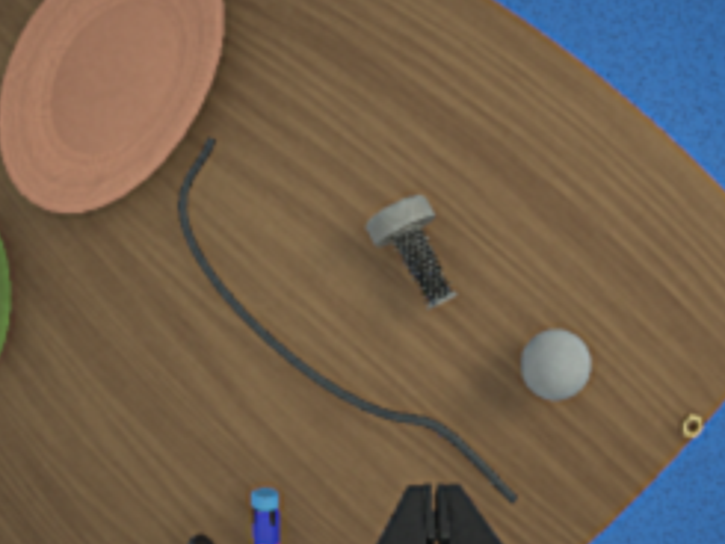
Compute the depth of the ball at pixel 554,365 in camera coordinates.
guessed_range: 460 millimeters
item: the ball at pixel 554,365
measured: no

260 millimeters

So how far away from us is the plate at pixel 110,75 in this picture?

366 millimeters

